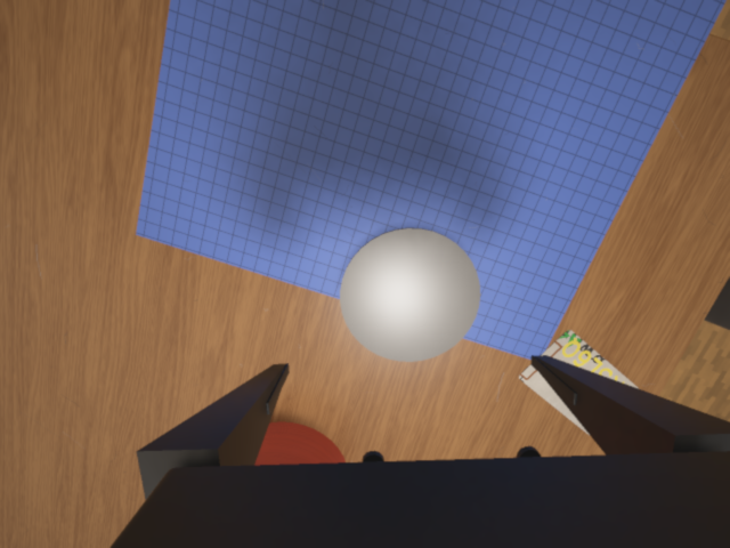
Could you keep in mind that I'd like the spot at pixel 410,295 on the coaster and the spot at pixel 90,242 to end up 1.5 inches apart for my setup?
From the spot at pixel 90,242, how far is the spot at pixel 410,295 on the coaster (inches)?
Approx. 9.3 inches
